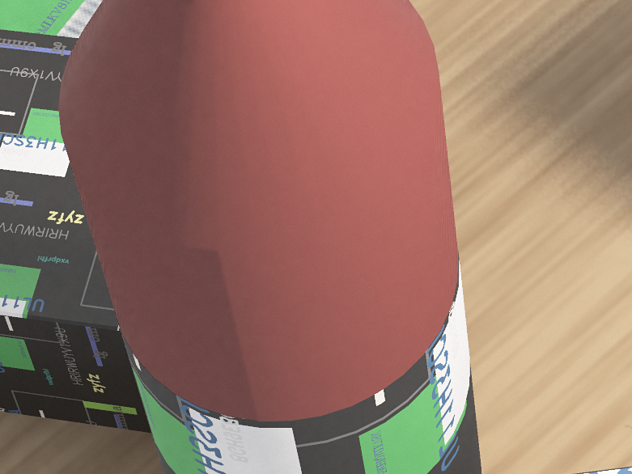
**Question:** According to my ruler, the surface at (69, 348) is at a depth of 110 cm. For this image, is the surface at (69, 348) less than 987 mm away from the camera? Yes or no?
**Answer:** no

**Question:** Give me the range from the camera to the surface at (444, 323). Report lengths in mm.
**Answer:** 925

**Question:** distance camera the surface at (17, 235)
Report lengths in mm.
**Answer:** 1107

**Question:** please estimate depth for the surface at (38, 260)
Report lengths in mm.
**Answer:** 1100

